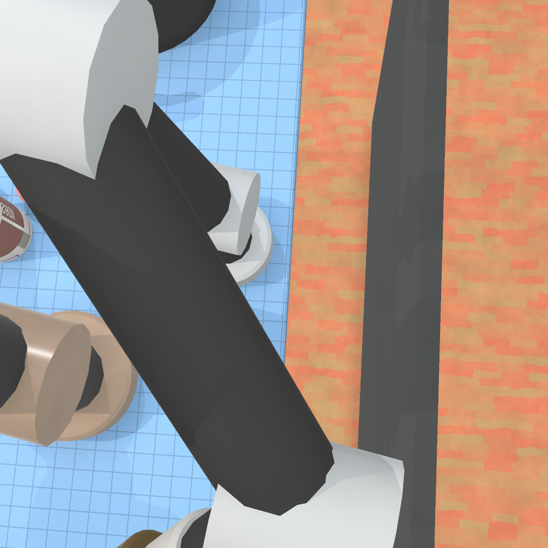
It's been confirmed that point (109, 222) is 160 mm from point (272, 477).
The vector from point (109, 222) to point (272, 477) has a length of 160 mm.
